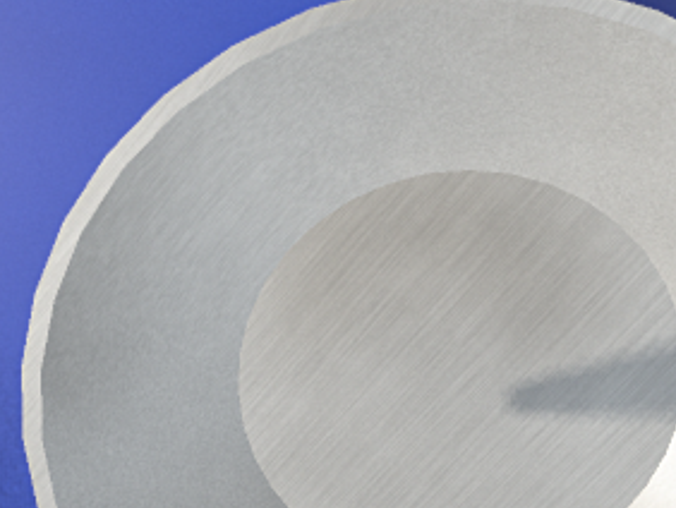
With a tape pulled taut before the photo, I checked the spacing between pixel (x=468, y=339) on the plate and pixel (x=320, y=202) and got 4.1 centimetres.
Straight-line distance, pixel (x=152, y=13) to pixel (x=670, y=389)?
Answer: 12.6 centimetres
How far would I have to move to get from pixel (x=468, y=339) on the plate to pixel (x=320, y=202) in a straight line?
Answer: 4.1 centimetres
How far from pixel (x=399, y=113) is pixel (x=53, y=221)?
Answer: 7.2 centimetres
